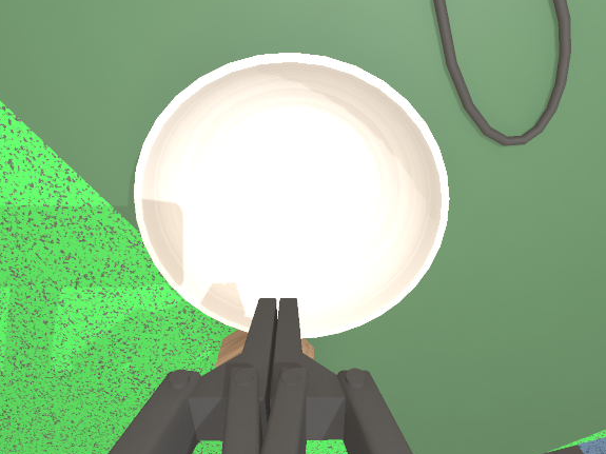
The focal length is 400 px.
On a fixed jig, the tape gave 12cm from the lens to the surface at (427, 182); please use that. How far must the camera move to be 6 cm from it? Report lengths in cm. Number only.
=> 6
